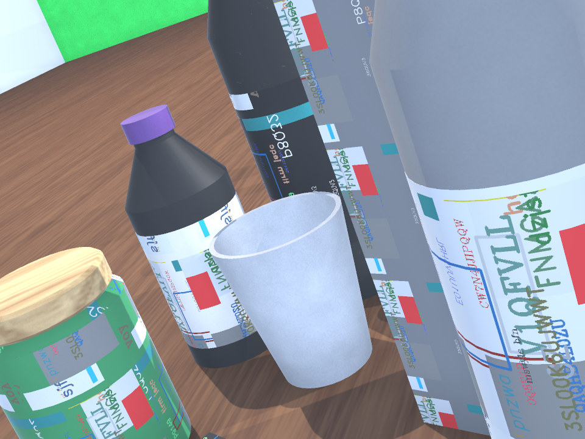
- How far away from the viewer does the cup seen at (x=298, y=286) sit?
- 0.405 meters
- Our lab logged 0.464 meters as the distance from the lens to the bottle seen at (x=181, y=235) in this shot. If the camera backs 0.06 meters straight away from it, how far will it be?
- 0.524 meters
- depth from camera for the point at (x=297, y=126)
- 0.473 meters
